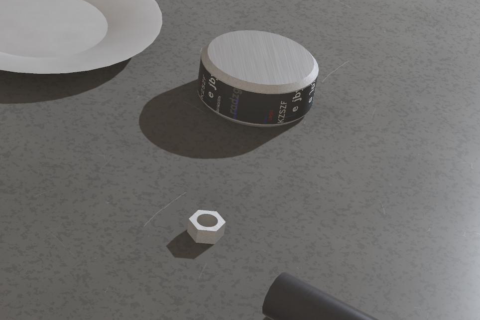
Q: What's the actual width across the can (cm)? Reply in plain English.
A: The can measures 8.3 centimeters across.
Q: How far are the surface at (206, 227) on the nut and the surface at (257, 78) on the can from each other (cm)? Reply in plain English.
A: Going straight from the surface at (206, 227) on the nut to the surface at (257, 78) on the can covers 14.3 centimeters.
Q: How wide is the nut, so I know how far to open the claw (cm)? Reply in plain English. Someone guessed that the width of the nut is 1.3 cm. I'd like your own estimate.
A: The nut measures 2.2 centimeters across.
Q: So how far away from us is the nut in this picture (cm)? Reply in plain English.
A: The distance from the camera to the nut is 67.1 centimeters.
